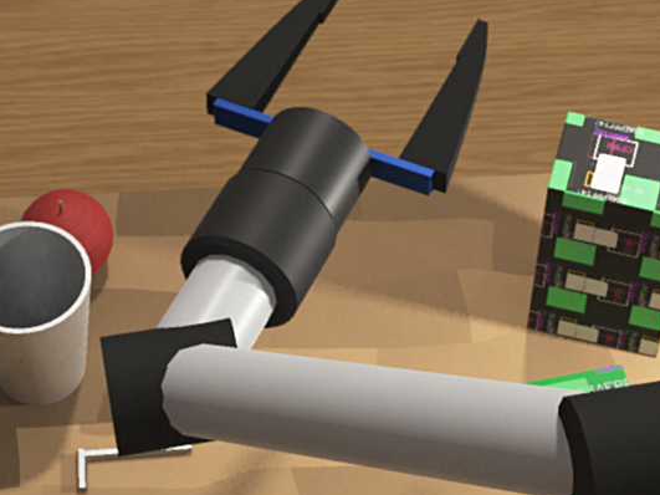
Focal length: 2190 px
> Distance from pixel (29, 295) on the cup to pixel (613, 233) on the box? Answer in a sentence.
Going straight from pixel (613, 233) on the box to pixel (29, 295) on the cup covers 0.39 m.
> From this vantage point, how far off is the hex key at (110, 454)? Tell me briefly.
The hex key at (110, 454) sits 1.42 m from the camera.
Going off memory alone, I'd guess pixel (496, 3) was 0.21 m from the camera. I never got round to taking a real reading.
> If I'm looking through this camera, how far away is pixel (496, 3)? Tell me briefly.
Pixel (496, 3) has a depth from the camera of 2.89 m.
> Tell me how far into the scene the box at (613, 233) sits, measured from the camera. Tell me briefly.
The scene depth at the box at (613, 233) is 1.37 m.
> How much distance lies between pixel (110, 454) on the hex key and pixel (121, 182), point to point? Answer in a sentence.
The Euclidean distance from pixel (110, 454) on the hex key to pixel (121, 182) measures 1.32 m.
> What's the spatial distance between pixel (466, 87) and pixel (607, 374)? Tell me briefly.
The 3D distance between pixel (466, 87) and pixel (607, 374) comes to 0.33 m.
